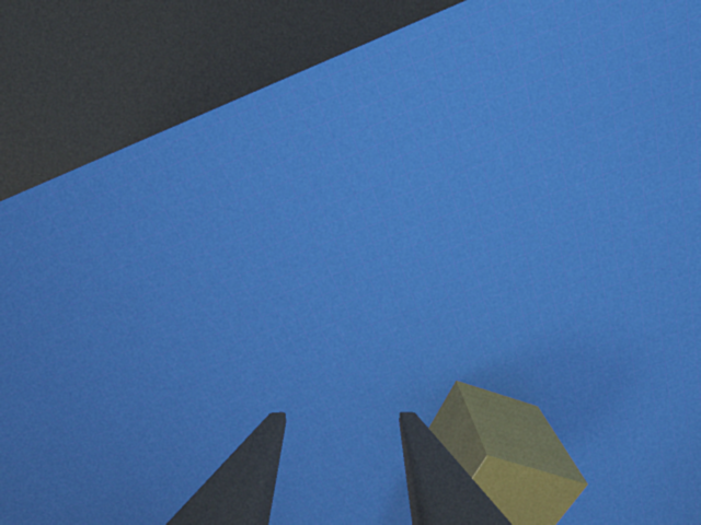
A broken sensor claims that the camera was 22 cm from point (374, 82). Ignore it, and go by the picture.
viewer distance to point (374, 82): 18 cm
